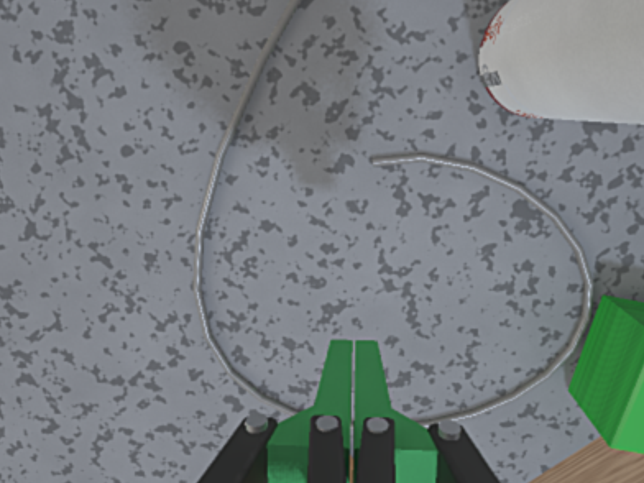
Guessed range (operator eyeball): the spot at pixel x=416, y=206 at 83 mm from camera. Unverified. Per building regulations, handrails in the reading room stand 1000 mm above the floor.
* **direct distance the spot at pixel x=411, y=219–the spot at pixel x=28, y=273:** 203 mm
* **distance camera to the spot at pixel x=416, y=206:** 214 mm
